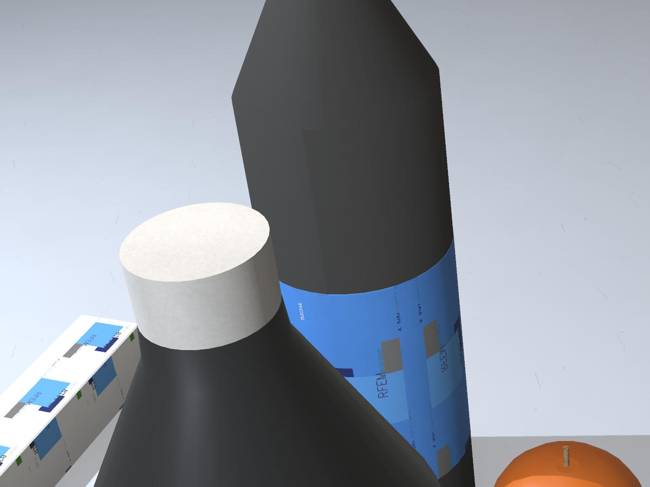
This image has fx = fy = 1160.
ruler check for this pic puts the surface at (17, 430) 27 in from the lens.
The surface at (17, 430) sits 27 in from the camera.
